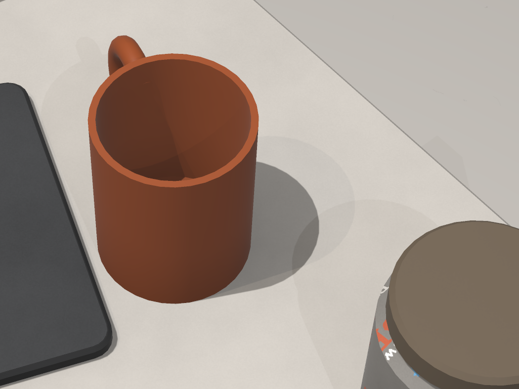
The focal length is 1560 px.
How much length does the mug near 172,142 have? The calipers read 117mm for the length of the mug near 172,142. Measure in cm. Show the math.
Physical span = 11.7 cm, as given
Answer: 11.7 cm
